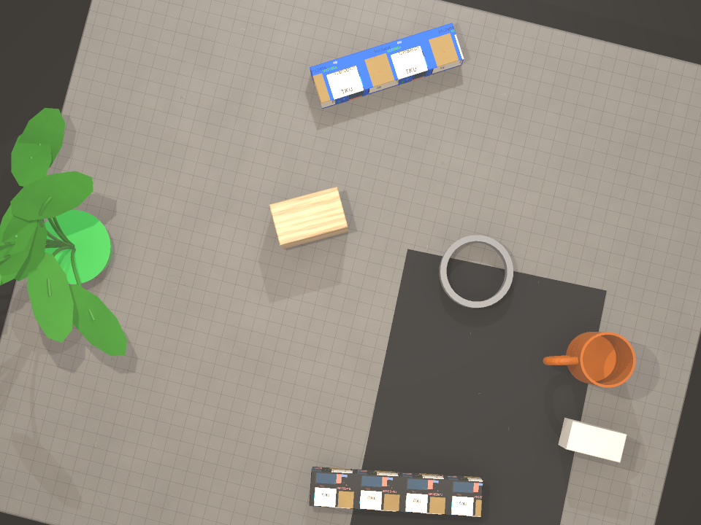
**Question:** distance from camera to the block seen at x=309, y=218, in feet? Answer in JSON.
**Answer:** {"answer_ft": 4.8}

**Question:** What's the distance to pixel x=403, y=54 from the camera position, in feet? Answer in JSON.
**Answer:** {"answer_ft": 5}

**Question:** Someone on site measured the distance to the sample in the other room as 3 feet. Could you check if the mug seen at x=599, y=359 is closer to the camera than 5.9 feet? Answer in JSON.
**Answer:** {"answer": true}

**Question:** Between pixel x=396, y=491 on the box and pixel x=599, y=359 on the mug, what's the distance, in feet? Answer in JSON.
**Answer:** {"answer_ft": 1}

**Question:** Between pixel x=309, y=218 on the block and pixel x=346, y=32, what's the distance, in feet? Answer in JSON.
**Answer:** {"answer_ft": 0.9}

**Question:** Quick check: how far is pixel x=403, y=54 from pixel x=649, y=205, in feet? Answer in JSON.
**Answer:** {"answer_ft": 1.2}

